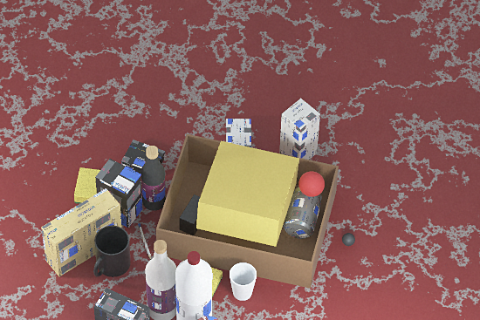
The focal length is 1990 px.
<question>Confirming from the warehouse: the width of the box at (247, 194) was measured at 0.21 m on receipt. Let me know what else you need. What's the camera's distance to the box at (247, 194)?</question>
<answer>4.88 m</answer>
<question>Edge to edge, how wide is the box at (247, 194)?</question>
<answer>0.21 m</answer>
